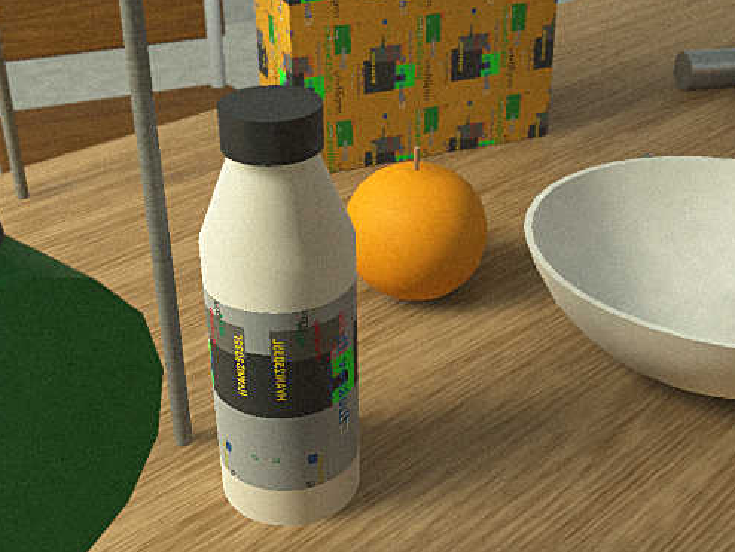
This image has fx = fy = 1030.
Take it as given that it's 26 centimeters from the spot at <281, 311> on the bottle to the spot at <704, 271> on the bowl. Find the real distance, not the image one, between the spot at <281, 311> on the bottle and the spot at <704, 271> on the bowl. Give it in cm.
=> 26
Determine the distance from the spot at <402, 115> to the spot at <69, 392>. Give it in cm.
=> 44.2
